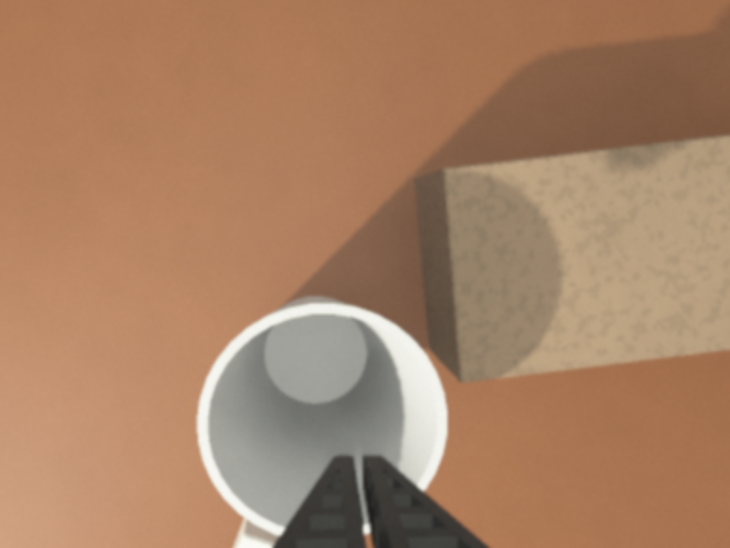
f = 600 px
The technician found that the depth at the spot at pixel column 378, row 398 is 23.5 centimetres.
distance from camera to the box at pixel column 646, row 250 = 21.9 centimetres.
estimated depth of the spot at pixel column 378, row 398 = 23.5 centimetres.
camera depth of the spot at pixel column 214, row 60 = 25.1 centimetres.
